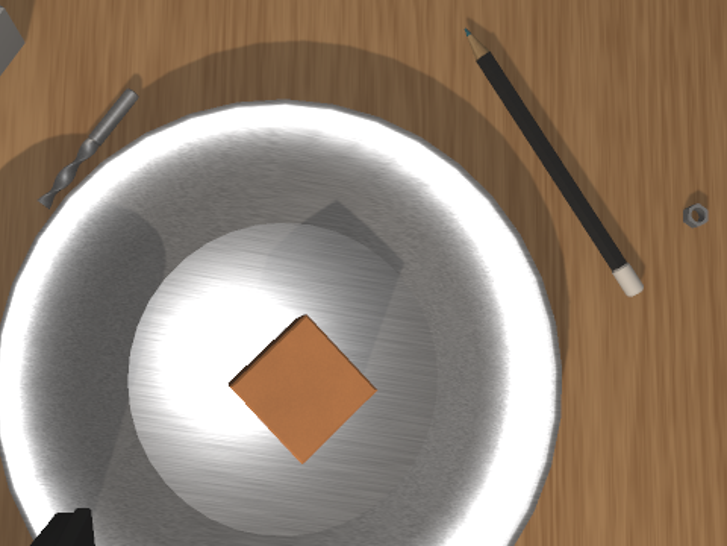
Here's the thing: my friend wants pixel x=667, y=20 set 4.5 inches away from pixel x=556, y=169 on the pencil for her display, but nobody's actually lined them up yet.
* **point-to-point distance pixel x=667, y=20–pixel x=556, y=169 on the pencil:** 3.9 inches
